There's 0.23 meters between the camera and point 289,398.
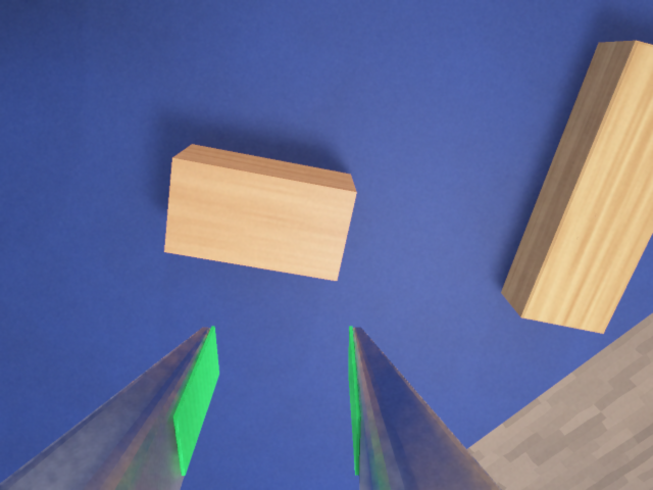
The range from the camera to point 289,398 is 0.23 meters.
